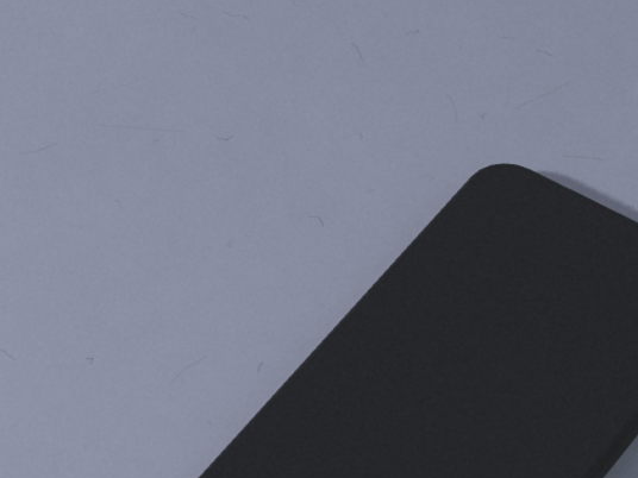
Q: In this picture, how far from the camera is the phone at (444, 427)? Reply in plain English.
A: About 0.765 m from the camera.
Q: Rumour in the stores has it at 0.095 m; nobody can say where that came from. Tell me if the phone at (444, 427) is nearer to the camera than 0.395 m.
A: no
